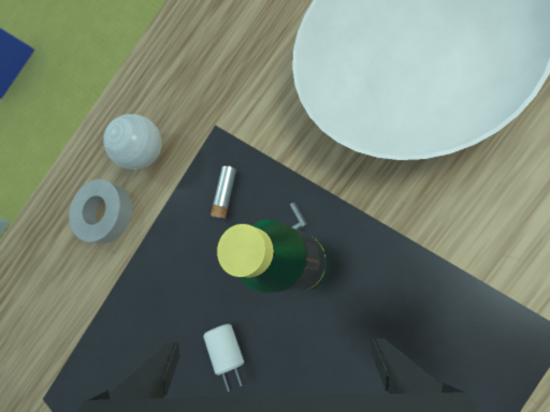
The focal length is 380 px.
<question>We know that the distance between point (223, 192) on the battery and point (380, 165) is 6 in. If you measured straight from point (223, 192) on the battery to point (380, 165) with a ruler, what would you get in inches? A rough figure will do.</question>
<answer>6 in.</answer>
